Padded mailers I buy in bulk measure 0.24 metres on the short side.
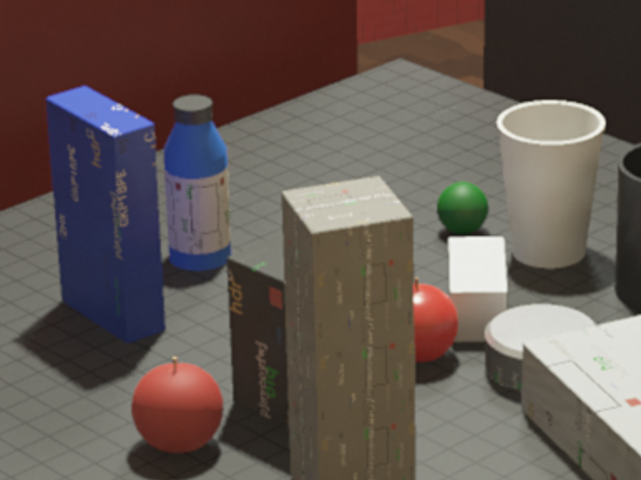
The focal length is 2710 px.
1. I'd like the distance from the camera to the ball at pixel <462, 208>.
2.2 metres
